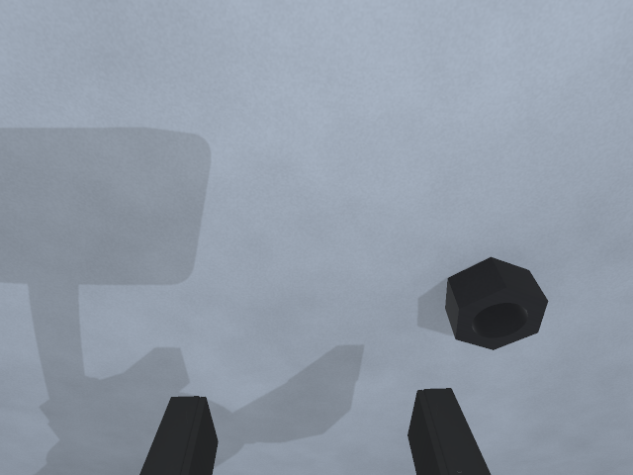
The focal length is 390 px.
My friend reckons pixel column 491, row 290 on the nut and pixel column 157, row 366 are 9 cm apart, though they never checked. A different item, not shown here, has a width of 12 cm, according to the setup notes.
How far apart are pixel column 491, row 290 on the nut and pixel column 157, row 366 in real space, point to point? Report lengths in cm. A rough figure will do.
Close to 13 cm.
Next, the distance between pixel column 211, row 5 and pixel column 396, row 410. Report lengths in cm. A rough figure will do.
The distance is about 17 cm.
